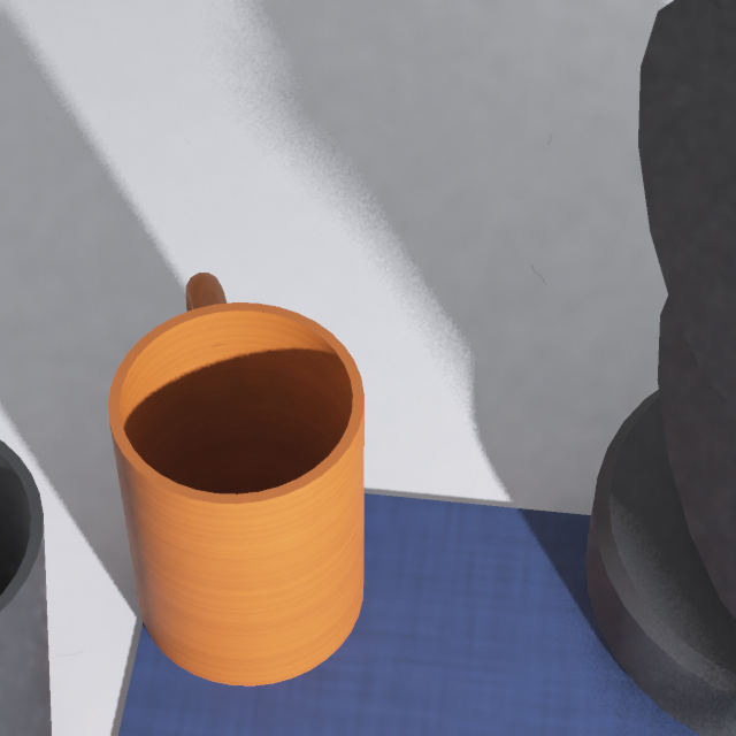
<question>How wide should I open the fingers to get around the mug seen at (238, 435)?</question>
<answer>6.4 cm wide.</answer>
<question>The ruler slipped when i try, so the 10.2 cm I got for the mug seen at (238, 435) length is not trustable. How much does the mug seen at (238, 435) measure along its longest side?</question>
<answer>It's about 11.1 cm long.</answer>
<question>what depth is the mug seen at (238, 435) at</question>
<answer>57.8 cm from the camera.</answer>
